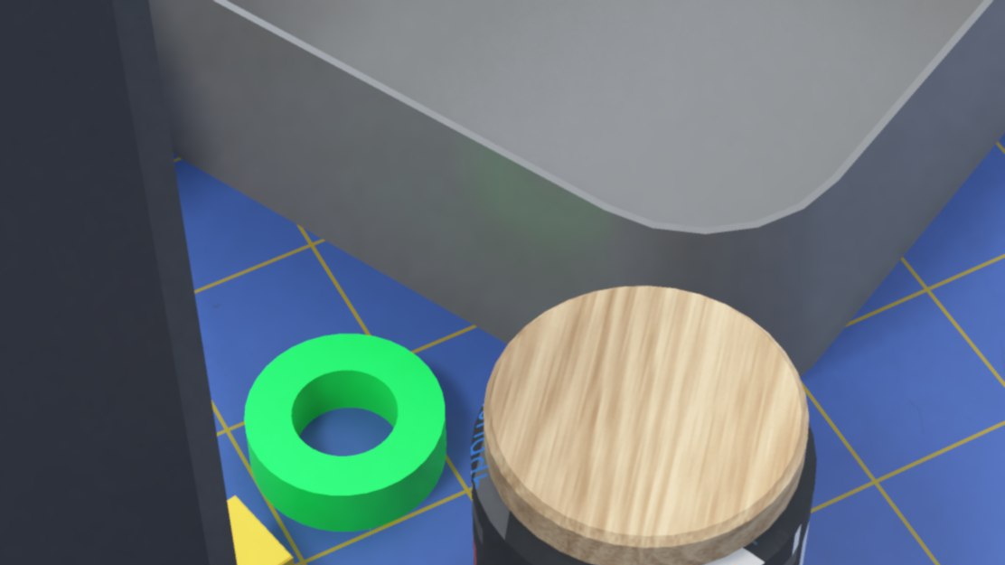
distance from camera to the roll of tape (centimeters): 77.3
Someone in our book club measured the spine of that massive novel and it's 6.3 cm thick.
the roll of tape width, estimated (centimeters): 5.9
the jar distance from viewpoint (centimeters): 63.6
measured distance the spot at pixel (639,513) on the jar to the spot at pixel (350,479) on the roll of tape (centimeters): 15.6
